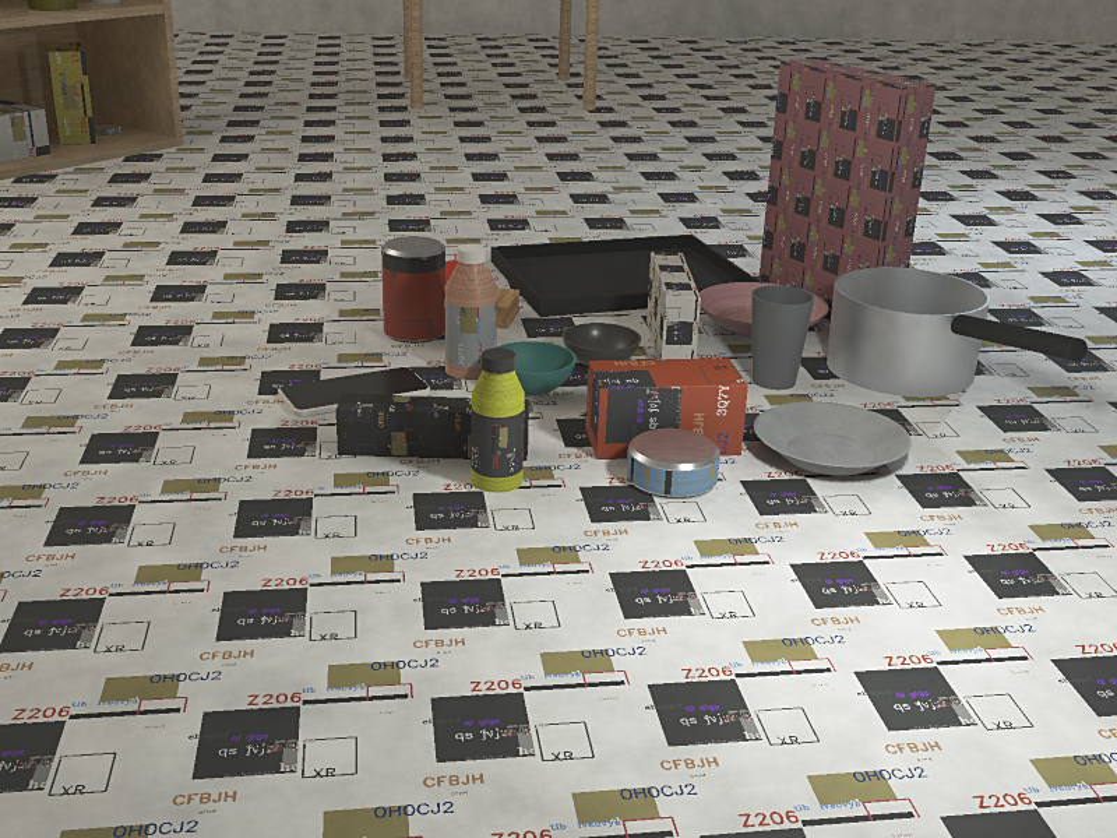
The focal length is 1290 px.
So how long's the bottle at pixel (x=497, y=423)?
Around 132 mm

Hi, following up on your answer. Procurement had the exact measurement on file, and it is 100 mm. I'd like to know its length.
100 mm

